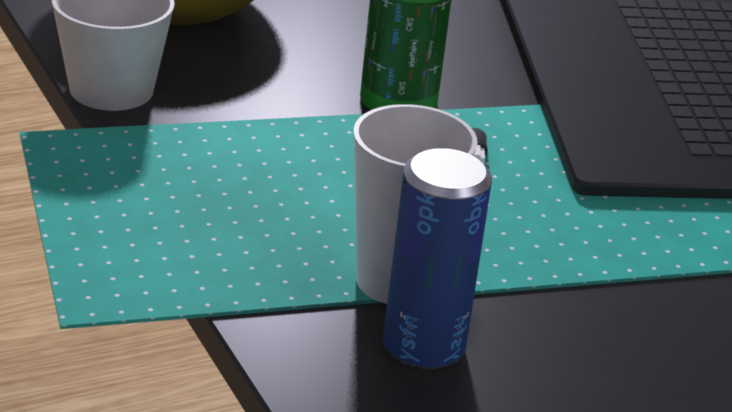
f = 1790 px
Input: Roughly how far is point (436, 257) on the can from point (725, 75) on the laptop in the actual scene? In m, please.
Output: 0.487 meters
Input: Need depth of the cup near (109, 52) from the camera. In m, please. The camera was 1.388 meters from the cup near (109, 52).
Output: 1.388 meters
